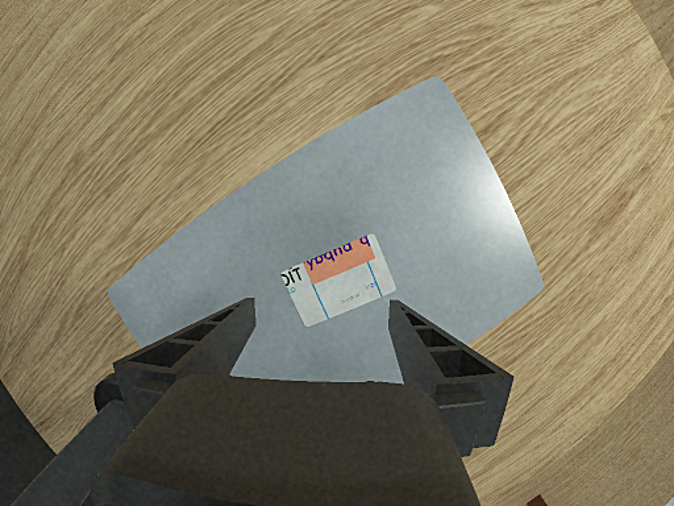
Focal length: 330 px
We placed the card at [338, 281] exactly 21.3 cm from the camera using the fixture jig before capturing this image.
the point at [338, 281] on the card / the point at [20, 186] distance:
30.7 cm
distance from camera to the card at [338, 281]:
21.3 cm
